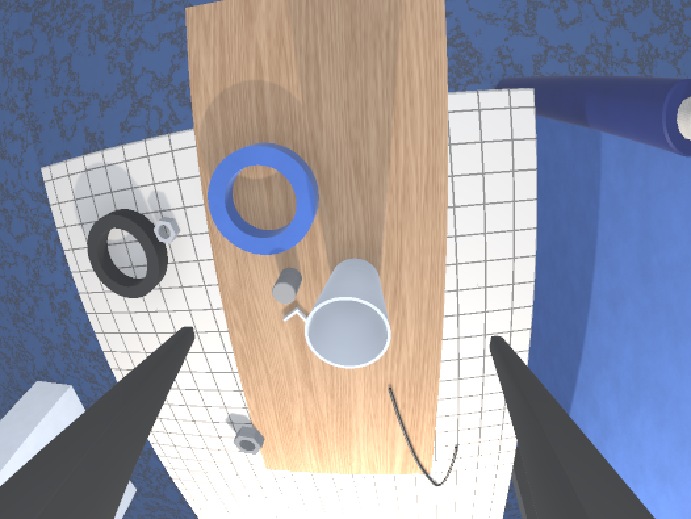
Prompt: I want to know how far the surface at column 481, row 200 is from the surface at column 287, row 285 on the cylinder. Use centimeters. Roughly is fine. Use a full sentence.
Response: Measured in 3D, the distance from the surface at column 287, row 285 on the cylinder to the surface at column 481, row 200 is 22 cm.

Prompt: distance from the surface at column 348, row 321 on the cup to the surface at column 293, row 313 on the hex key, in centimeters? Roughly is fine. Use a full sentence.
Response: Going straight from the surface at column 348, row 321 on the cup to the surface at column 293, row 313 on the hex key covers 8 cm.

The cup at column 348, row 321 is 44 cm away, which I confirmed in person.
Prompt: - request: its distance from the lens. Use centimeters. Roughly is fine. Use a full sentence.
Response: The z-distance from the camera to the cup at column 348, row 321 is 44 cm.

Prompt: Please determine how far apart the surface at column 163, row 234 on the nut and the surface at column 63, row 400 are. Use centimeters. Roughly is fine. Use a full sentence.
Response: Measured point to point, the surface at column 163, row 234 on the nut and the surface at column 63, row 400 are 173 cm apart.

